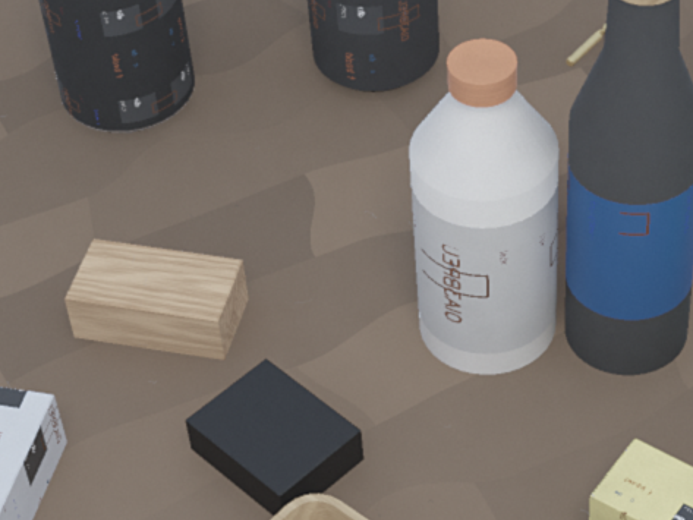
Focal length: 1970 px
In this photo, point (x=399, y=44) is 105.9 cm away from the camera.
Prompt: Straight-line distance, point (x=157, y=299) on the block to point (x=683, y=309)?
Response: 25.1 cm

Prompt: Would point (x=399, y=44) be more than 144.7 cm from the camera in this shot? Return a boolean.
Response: False

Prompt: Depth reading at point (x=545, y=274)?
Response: 91.1 cm

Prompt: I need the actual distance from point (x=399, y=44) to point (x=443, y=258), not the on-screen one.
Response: 20.2 cm

